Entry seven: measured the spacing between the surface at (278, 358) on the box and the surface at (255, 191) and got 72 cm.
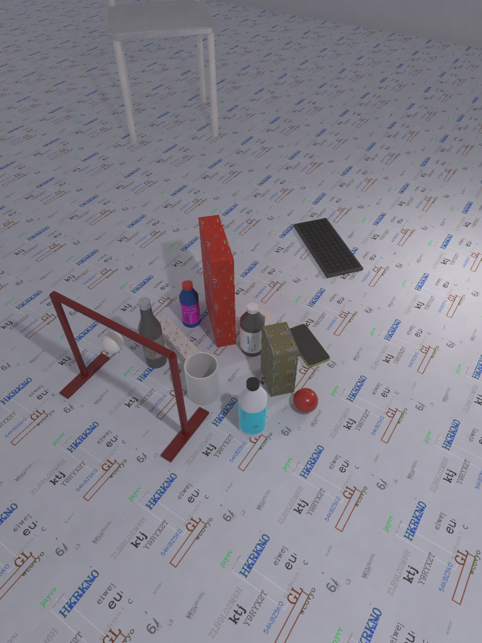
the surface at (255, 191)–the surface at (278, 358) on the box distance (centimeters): 72
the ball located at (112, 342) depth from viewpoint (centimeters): 78
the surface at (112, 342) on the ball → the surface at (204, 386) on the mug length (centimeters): 19
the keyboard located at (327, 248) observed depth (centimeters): 122
